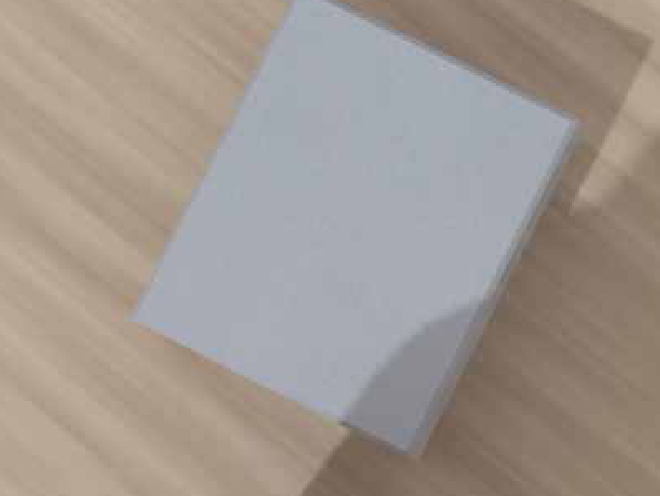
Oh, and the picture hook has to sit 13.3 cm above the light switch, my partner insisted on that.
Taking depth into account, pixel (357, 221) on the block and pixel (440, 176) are 1.2 cm apart.
